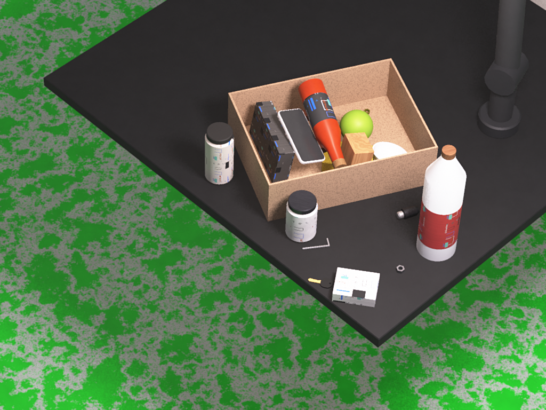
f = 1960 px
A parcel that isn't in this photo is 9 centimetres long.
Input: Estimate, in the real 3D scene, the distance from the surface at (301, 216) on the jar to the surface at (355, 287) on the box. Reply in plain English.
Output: Straight-line distance, the surface at (301, 216) on the jar to the surface at (355, 287) on the box: 20 centimetres.
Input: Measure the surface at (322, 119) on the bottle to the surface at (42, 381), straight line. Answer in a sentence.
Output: In the real scene, the surface at (322, 119) on the bottle and the surface at (42, 381) are separated by 123 centimetres, point to point.
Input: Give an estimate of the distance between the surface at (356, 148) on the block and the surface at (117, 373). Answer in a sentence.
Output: The distance from the surface at (356, 148) on the block to the surface at (117, 373) is 114 centimetres.
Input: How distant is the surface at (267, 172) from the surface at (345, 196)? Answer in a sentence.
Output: As the crow flies, the surface at (345, 196) to the surface at (267, 172) is 19 centimetres.
